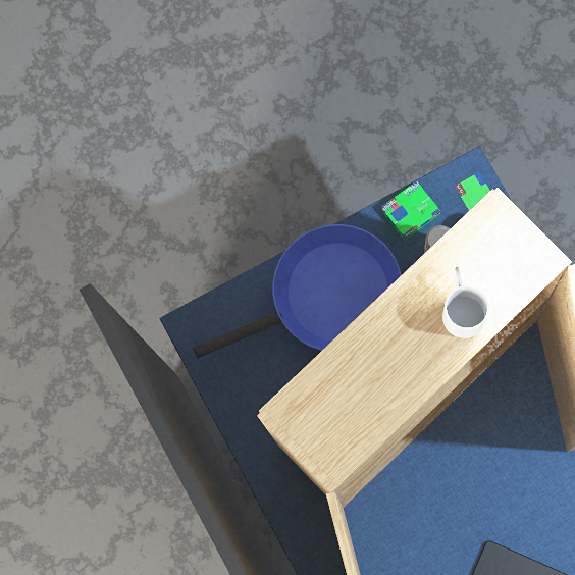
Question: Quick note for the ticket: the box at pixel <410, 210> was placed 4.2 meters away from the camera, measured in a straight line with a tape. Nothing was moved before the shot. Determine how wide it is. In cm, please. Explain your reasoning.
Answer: Distance = 420.0 cm (as stated)
Opposite edges: (392, 224), (428, 197)
Apparent span = sqrt((428 - 392)^2 + (224 - 197)^2) = 45 px
Focal length: about 1690 px
Actual span = distance * apparent span / focal length = 420.0 * 45 / 1690 = 11.2 cm
